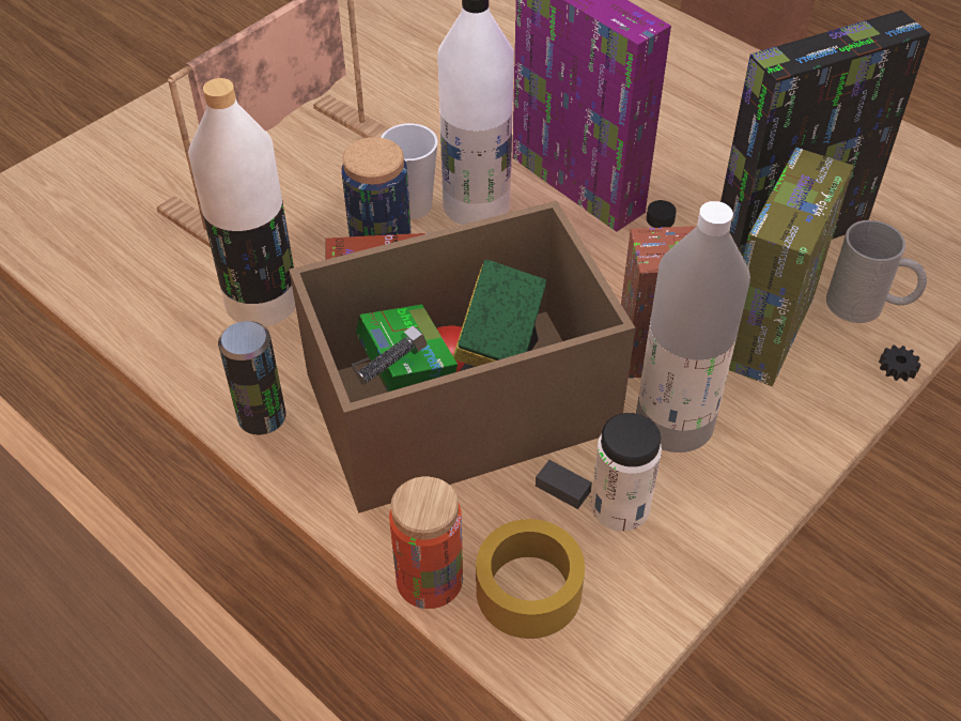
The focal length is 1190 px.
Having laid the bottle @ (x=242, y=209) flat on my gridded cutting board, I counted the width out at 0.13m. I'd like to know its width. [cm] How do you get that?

Actual span ≈ 13.0 cm (given)
There's nothing to calculate: the width is 13.0 cm.
